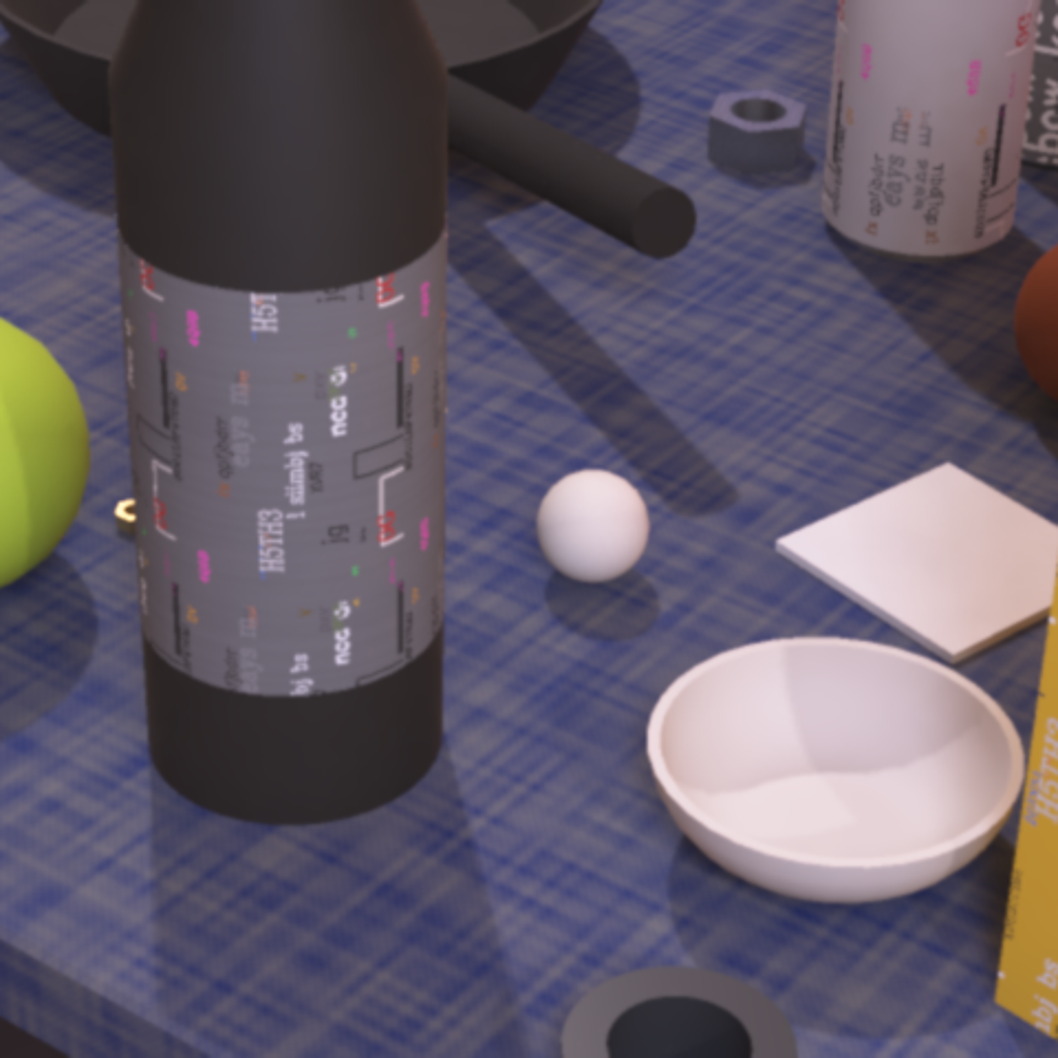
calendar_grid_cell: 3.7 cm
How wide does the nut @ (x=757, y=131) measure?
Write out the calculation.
Depth ≈ 104.9 cm
Endpoints: (708, 132), (803, 132)
Apparent span = 803 − 708 = 95 px
Focal length ≈ 2960 px
True span = depth × apparent span ÷ focal length = 104.9 × 95 ÷ 2960 = 3.4 cm
